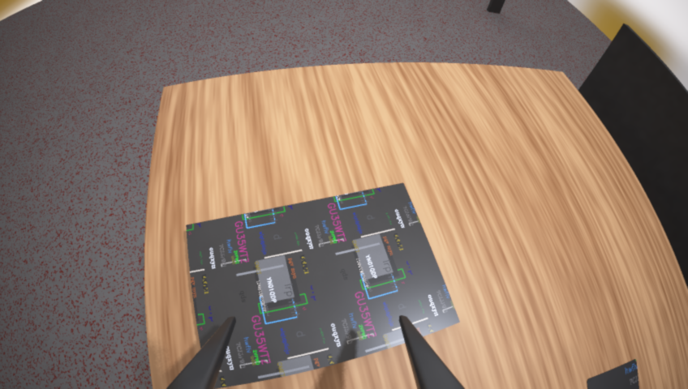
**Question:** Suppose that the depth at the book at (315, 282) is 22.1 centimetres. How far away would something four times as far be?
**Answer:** 88.4 centimetres.

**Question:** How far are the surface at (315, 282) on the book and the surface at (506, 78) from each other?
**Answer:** 38.7 centimetres.

